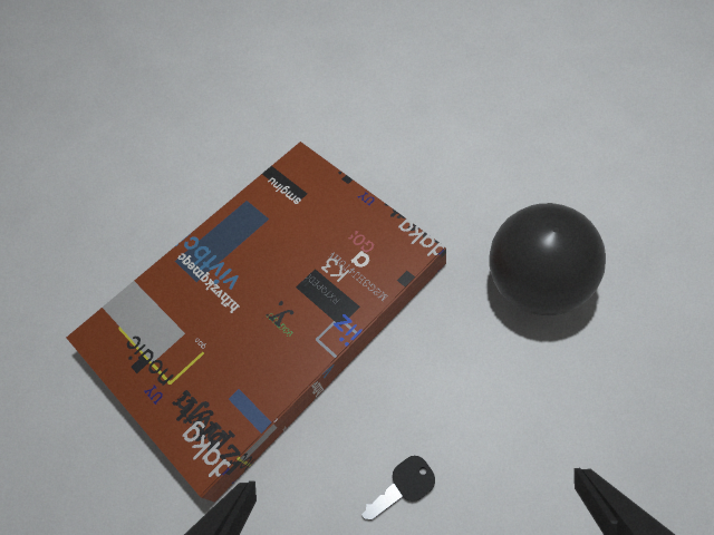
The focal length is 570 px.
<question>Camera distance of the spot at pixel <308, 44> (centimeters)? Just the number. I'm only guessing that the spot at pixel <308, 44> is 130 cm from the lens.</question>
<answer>49.9</answer>
